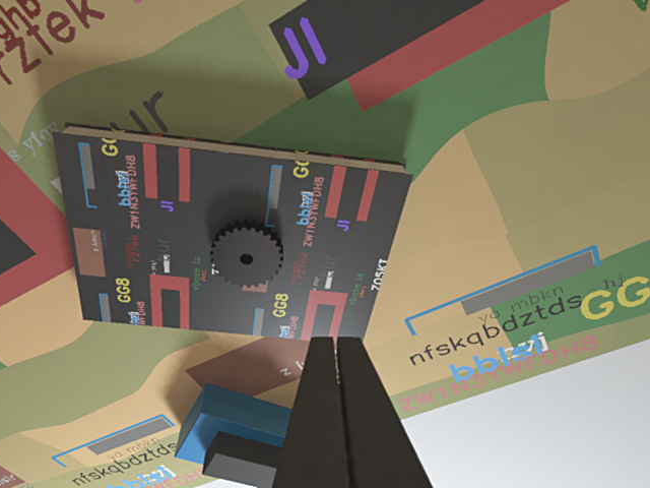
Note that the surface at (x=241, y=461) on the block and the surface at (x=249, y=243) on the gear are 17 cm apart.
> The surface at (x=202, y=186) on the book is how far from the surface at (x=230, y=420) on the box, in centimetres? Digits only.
17.8
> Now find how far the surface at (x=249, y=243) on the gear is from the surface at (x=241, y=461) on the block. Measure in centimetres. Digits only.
17
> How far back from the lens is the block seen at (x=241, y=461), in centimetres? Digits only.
30.6
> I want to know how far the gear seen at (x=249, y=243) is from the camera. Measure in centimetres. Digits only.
23.3
